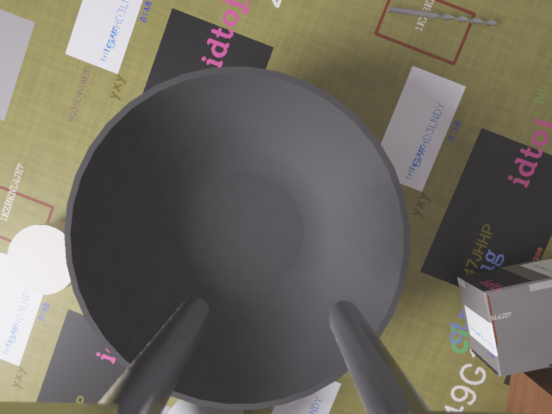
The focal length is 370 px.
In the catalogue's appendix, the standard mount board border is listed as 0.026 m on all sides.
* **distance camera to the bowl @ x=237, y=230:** 0.21 m.
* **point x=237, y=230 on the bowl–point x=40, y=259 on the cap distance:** 0.11 m.
